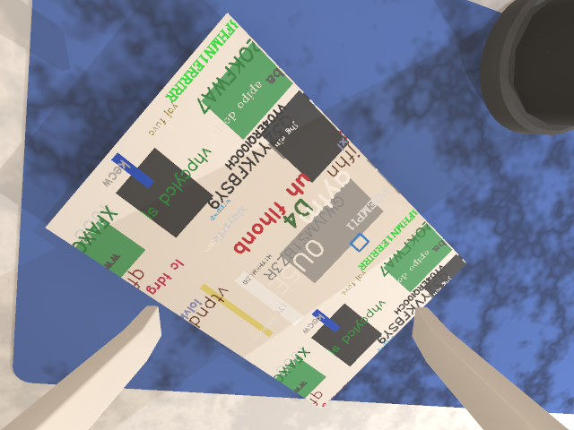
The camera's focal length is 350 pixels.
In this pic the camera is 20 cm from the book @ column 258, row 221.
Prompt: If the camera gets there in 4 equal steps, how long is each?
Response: 5 cm

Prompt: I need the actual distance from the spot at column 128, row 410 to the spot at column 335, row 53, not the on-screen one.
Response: 27.1 cm

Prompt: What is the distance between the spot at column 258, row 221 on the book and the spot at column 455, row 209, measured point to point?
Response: 14 cm

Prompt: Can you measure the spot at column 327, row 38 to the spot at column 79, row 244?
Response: 17.7 cm

